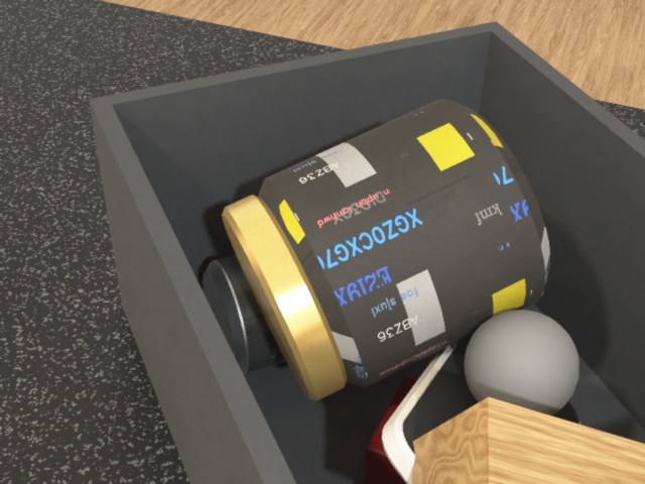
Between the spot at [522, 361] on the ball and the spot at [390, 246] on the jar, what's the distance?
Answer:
about 5.9 cm
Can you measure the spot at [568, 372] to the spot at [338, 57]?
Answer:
about 18.4 cm
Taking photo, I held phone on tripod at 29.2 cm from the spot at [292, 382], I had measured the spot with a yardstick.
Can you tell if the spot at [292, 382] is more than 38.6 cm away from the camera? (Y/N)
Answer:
N
